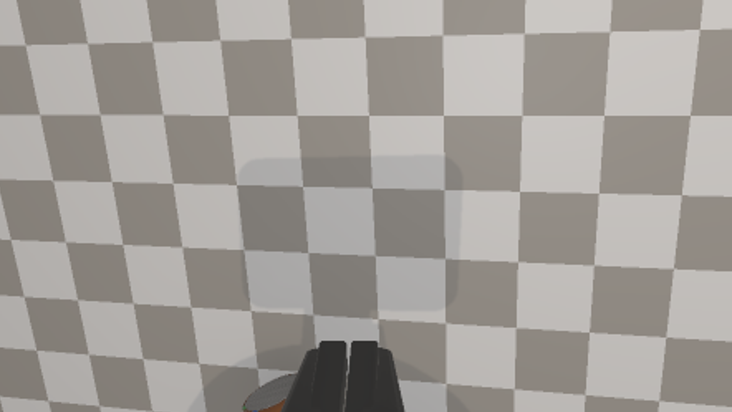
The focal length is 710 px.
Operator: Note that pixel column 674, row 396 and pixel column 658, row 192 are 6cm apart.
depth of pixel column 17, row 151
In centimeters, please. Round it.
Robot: Approx. 22cm
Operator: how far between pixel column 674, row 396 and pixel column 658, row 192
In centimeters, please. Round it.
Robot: 6cm
